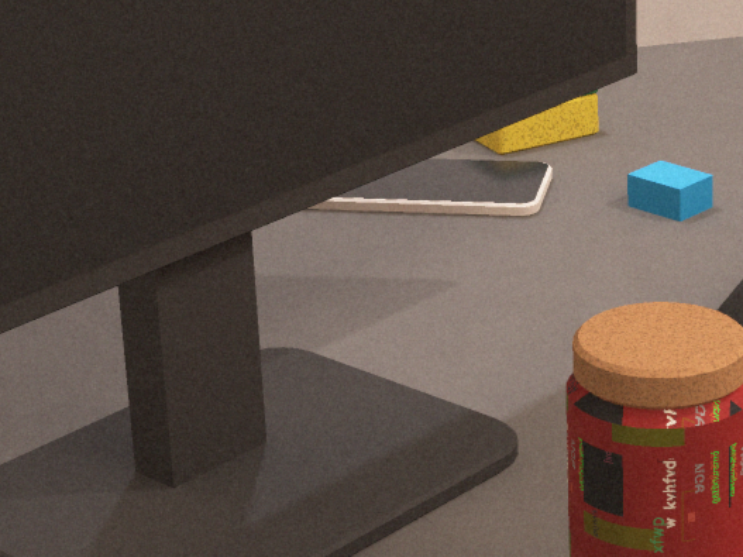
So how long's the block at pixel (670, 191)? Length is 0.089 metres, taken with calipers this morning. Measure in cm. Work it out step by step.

Physical size = 8.9 cm (from the question)
So the length is 8.9 cm.
